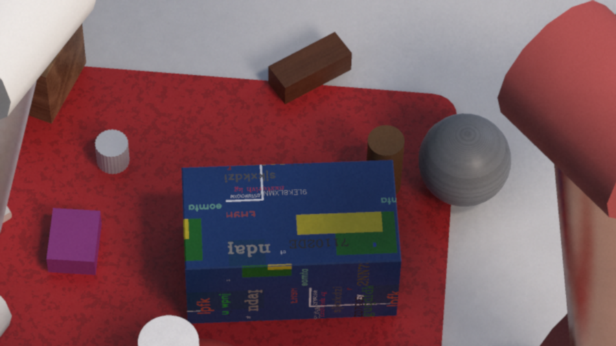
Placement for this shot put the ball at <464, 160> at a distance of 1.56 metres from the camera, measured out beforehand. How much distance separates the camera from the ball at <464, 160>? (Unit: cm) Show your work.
Distance from the camera ≈ 156.0 cm (from the question)
So the depth is 156.0 cm.
